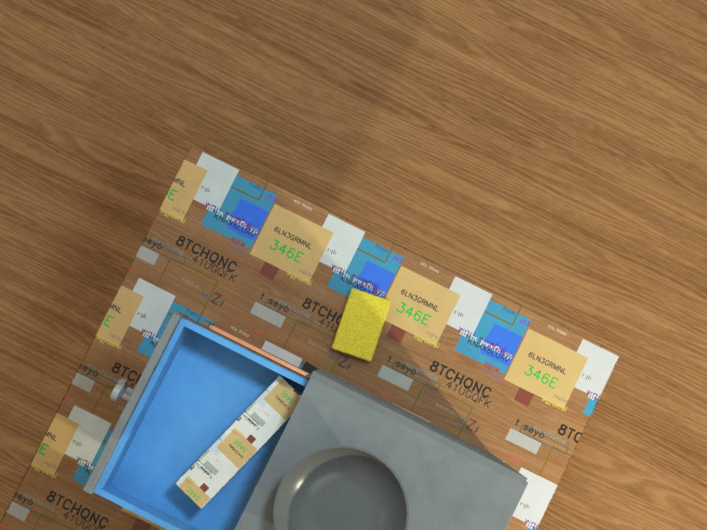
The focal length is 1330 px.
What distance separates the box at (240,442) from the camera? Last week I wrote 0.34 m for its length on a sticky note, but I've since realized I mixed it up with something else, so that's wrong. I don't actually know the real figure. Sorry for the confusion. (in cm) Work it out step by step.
Physical span ≈ 20.1 cm
Edges: (188, 495), (293, 387)
Span in the image = √((293 − 188)² + (495 − 387)²) = 151 px
Depth = focal length × physical span / span in the image = 1330 × 20.1 / 151 = 177.0 cm
